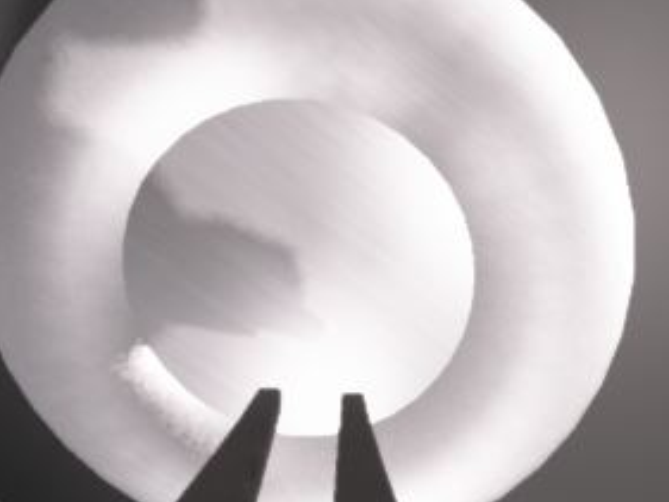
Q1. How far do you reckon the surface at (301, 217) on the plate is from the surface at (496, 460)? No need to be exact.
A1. 0.11 m.

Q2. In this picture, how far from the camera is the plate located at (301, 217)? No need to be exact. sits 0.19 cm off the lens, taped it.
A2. About 0.19 m, going by the photo. Is 0.19 cm a typo?

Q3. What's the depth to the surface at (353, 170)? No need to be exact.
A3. 0.18 m.

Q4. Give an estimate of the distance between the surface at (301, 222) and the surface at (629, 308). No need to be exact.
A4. 0.11 m.

